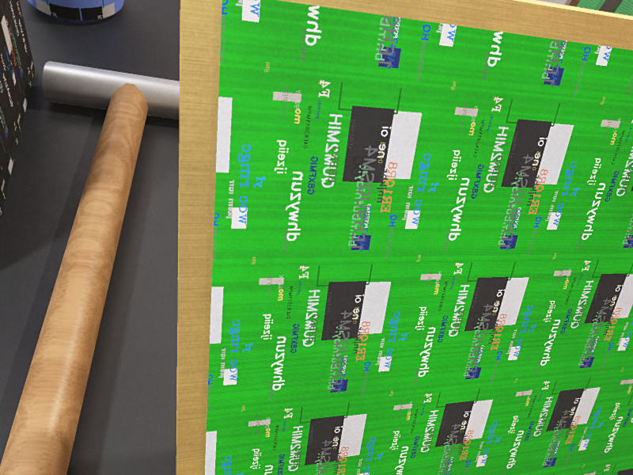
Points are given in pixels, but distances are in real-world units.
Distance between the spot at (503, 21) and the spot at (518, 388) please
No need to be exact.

0.13 meters

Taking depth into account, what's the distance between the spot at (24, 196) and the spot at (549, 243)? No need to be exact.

0.28 meters

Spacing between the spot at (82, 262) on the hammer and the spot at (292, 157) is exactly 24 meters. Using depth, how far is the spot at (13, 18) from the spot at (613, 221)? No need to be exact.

0.35 meters

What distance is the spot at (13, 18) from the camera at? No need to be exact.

0.31 meters

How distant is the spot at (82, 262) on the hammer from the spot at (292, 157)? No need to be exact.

It looks closer to 0.17 meters, so I'd double-check that 24 meters.

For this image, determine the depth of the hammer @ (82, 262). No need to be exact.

0.25 meters

